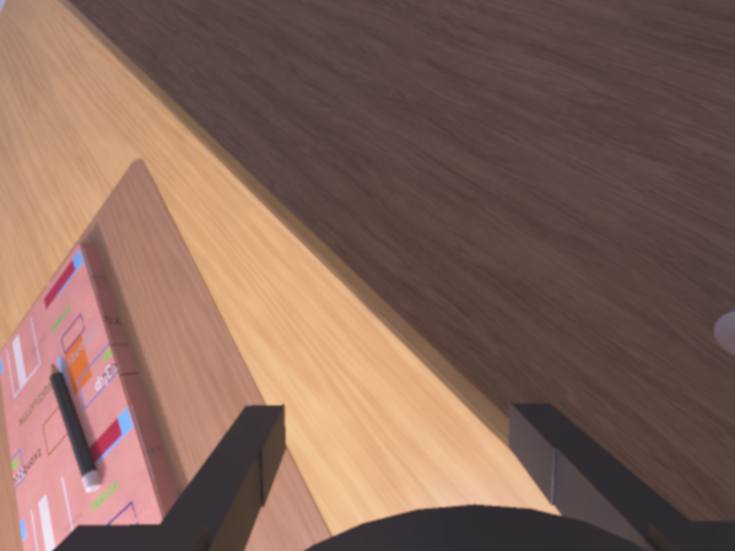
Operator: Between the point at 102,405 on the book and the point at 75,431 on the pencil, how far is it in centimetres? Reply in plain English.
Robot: The point at 75,431 on the pencil and the point at 102,405 on the book are 2.3 cm apart.
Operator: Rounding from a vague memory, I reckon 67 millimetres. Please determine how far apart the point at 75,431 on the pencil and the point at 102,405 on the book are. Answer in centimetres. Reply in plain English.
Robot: A straight line from the point at 75,431 on the pencil to the point at 102,405 on the book would be 2.3 cm long.
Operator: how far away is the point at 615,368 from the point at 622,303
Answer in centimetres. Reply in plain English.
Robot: Going straight from the point at 622,303 to the point at 615,368 covers 14.5 cm.
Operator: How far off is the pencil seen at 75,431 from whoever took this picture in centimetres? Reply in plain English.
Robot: The scene depth at the pencil seen at 75,431 is 21.6 cm.
